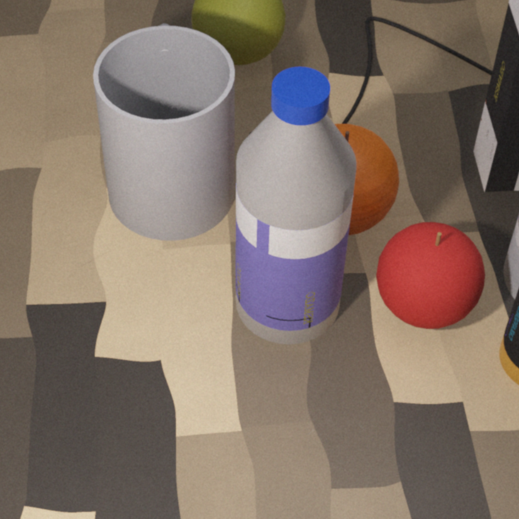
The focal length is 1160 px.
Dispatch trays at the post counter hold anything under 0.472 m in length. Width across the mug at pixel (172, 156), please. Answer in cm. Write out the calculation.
Depth: about 72.4 cm
Edges: (101, 140), (234, 123)
Size in the image = sqrt((234 - 101)^2 + (140 - 123)^2) = 134 px
Physical size = depth * size in the image / focal length = 72.4 * 134 / 1160 = 8.4 cm
